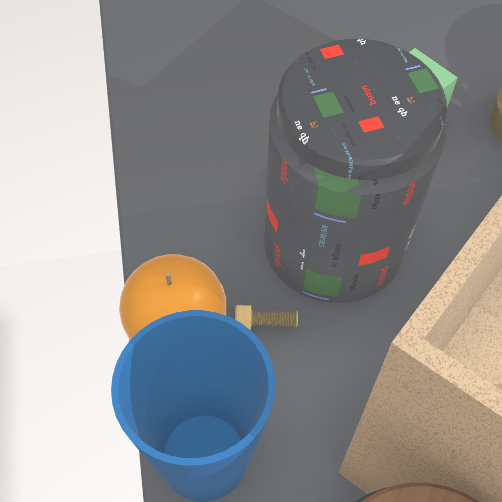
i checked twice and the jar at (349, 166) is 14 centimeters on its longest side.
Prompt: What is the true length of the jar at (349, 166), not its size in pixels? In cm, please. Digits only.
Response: 14

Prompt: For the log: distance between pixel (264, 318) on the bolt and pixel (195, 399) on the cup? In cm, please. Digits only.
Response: 6.2

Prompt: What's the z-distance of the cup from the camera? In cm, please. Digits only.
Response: 36.7

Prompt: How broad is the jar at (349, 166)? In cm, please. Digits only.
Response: 7.9

